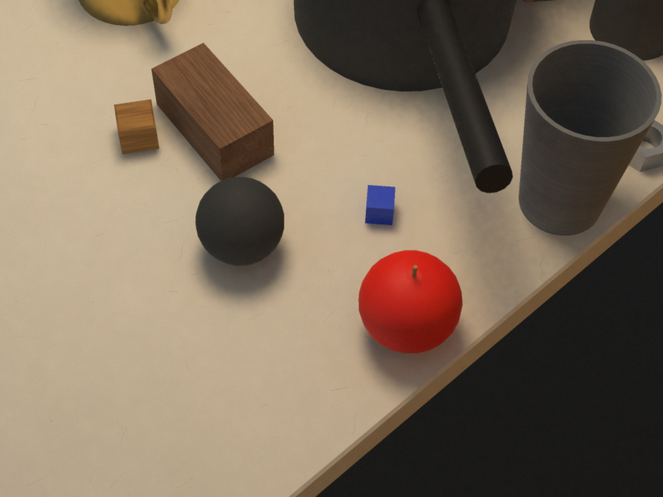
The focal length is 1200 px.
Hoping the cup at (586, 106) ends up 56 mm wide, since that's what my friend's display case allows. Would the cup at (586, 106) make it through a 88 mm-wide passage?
Yes
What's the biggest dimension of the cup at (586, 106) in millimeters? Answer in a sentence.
I'd say 128 mm.
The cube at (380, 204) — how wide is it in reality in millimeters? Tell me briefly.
18 mm, roughly.
